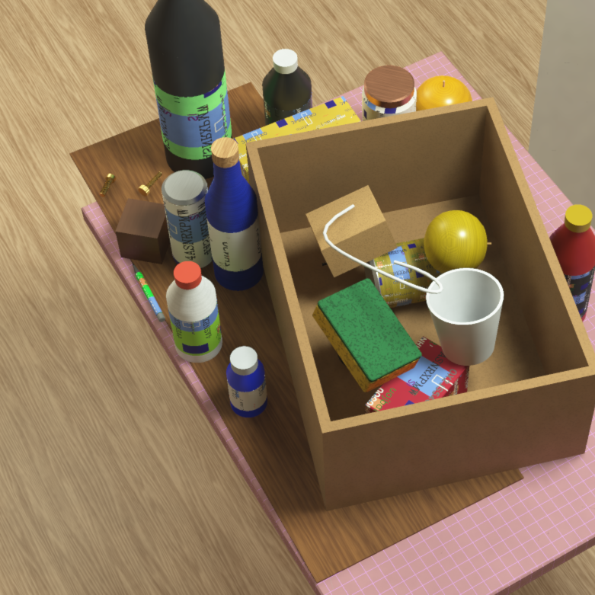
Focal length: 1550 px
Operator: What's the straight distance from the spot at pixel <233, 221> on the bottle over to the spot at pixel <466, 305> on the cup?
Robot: Approximately 0.28 meters.
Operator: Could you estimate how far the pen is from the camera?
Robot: Approximately 1.87 meters.
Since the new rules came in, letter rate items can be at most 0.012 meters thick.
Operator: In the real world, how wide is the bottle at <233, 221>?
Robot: About 0.06 meters.
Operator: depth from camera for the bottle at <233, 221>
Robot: 1.77 meters.
